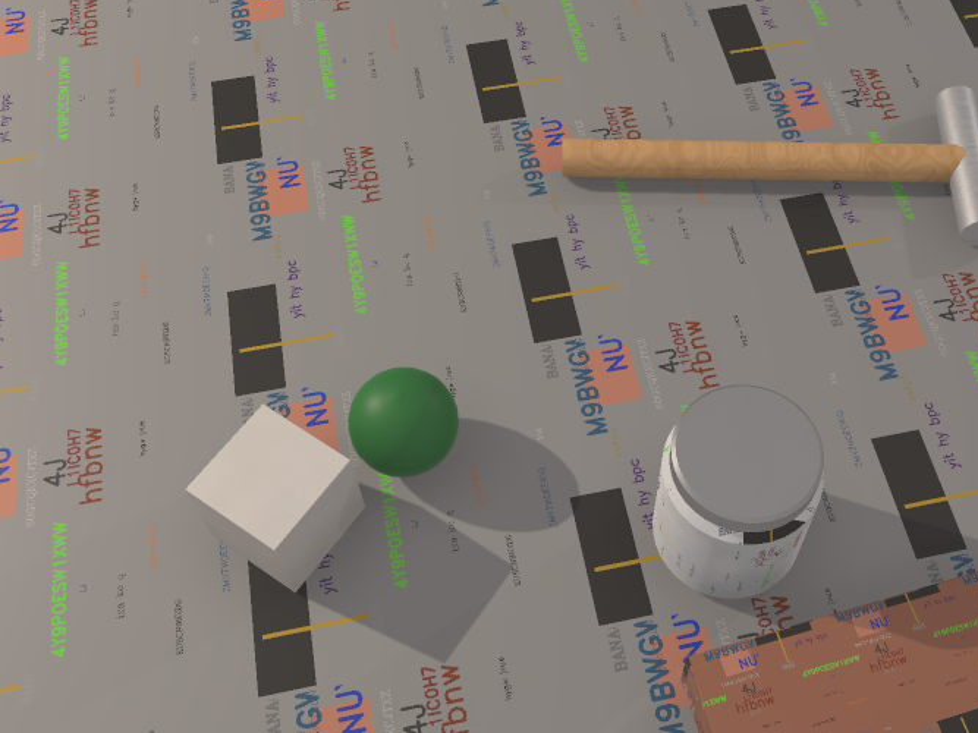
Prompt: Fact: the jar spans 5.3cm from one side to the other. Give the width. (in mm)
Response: 53 mm

